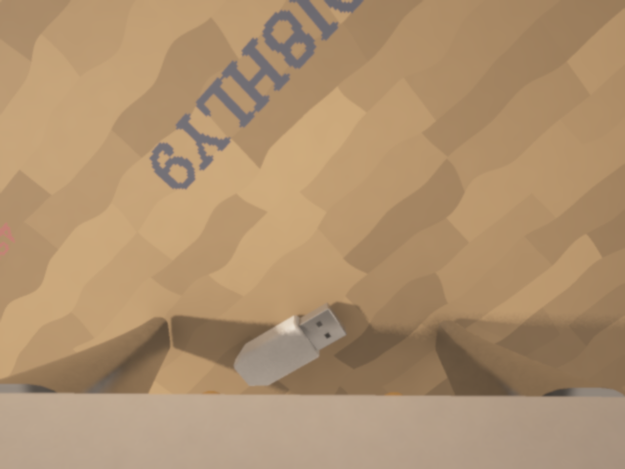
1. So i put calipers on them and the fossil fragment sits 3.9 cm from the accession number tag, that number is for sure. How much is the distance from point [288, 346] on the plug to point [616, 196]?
11.7 cm
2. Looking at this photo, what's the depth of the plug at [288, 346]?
11.4 cm
